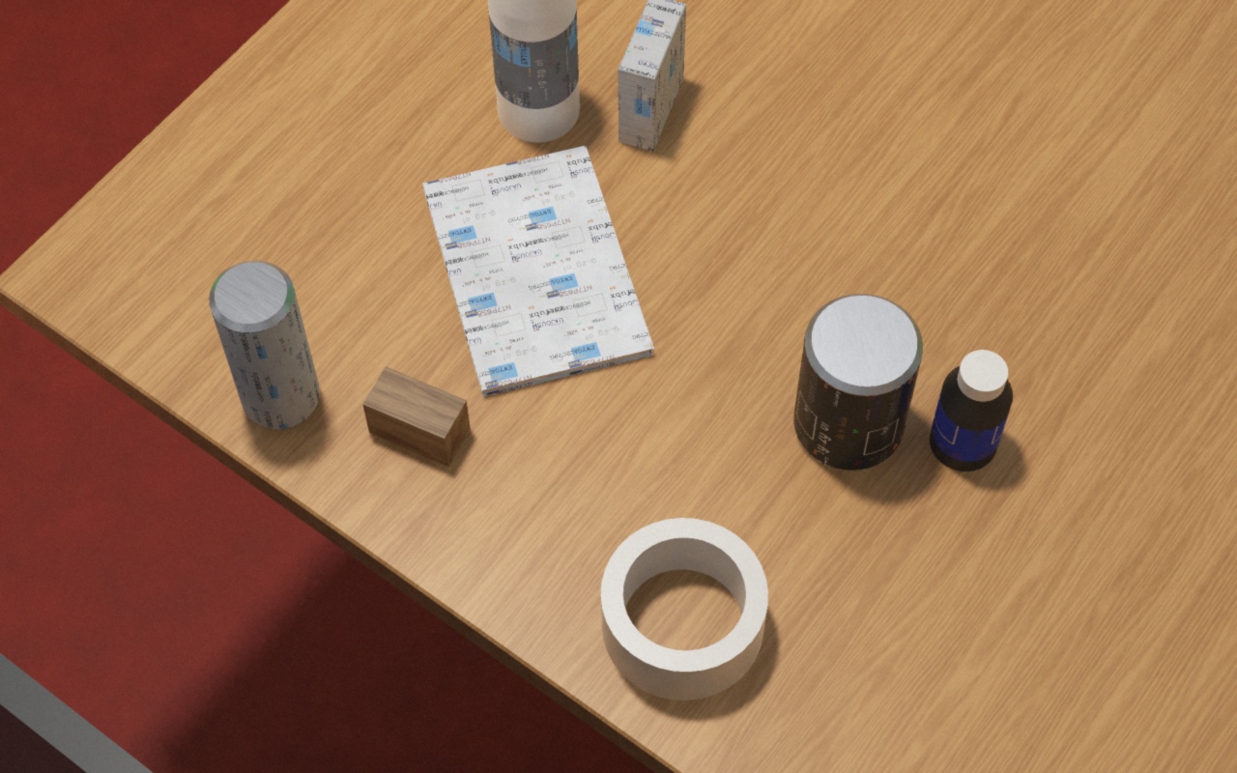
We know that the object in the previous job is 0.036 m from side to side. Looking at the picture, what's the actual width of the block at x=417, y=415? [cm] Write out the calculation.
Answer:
Depth ≈ 139.9 cm
Edge pixels: (403, 446), (429, 386)
Size in pixels = √((429 - 403)² + (446 - 386)²) = 65 px
Focal length ≈ 2130 px
Real size = depth · size in pixels / focal length = 139.9 · 65 / 2130 = 4.3 cm
